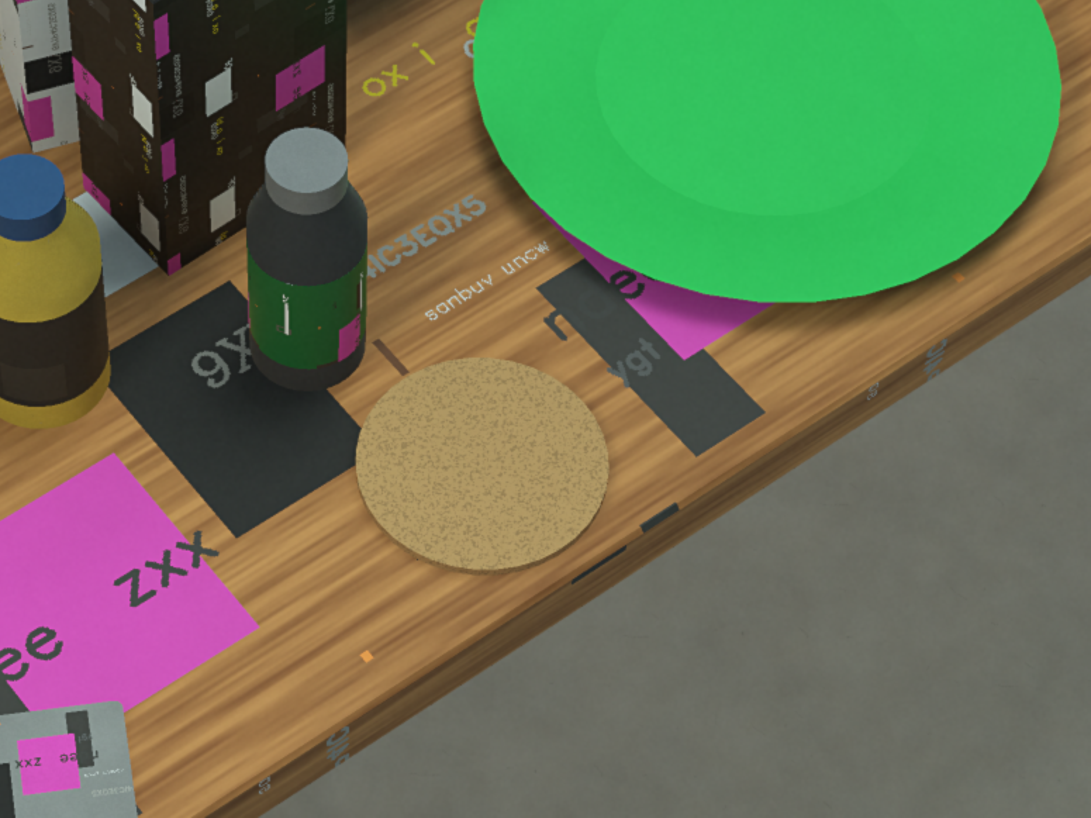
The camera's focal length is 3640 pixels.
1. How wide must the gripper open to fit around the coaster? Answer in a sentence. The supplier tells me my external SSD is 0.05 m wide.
That'd be about 0.09 m.
